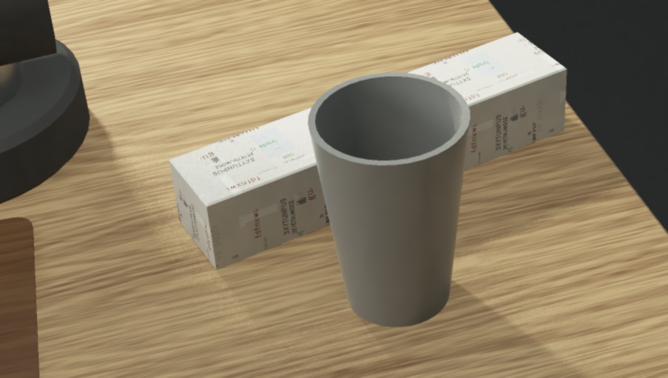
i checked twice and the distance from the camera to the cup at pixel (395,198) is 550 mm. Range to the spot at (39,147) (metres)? Roughly 0.688 m
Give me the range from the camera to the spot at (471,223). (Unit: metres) Roughly 0.656 m
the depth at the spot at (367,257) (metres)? Roughly 0.577 m
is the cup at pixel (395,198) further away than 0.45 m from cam Yes
